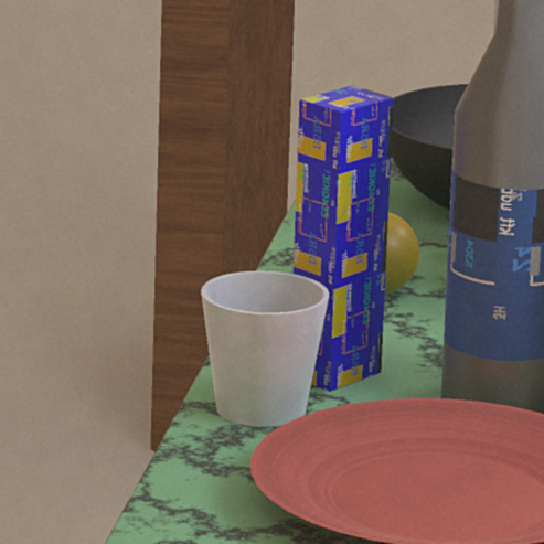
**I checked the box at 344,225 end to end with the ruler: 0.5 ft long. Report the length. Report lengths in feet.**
0.5

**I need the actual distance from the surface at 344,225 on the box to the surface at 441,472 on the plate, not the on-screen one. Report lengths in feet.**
0.5

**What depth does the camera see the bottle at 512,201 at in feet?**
5.5

